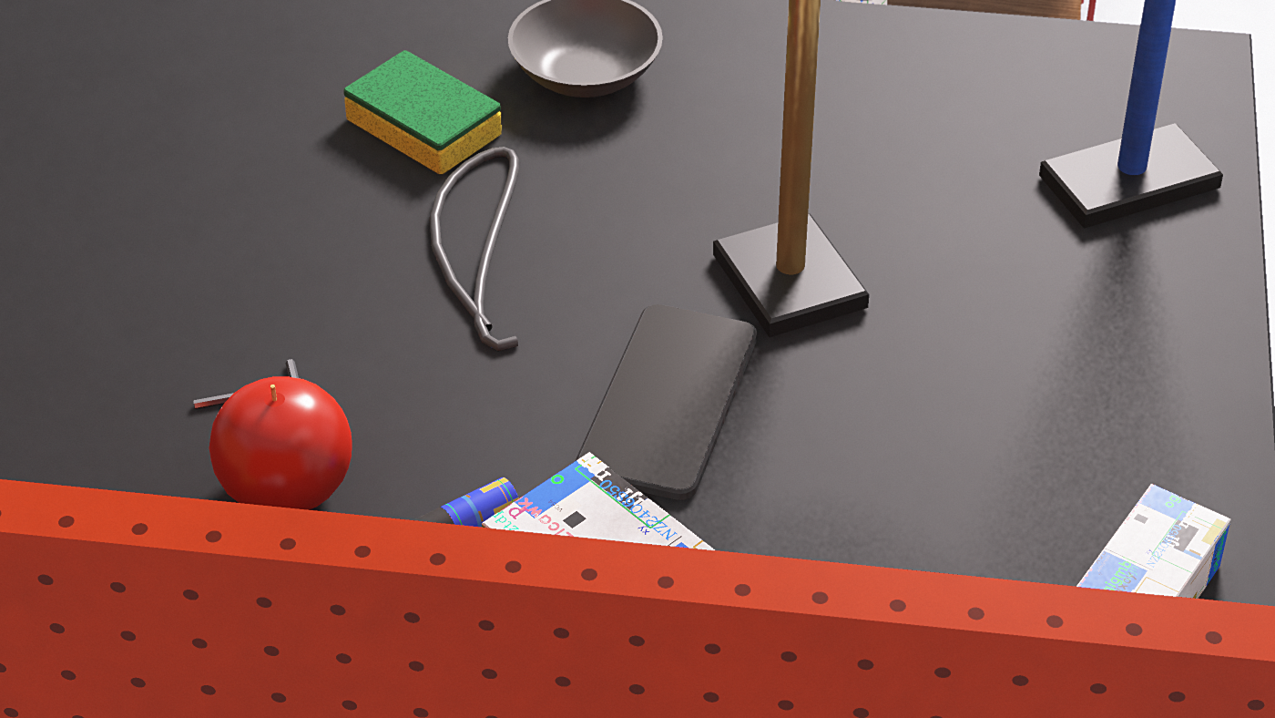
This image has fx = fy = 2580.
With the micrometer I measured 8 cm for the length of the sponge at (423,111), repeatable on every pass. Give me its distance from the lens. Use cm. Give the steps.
Real span = 8.0 cm, as given
Edge pixels: (363, 76), (482, 146)
Span in pixels = √((482 - 363)² + (146 - 76)²) = 138 px
Depth = focal length × real span / span in pixels = 2580 × 8.0 / 138 = 149.6 cm
